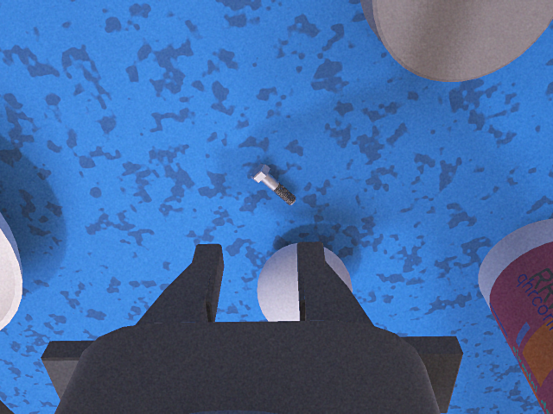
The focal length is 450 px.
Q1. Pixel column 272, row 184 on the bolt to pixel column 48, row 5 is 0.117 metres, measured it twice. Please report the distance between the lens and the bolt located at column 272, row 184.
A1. approx. 0.213 metres

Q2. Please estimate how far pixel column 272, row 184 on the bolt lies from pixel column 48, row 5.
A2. 0.117 metres

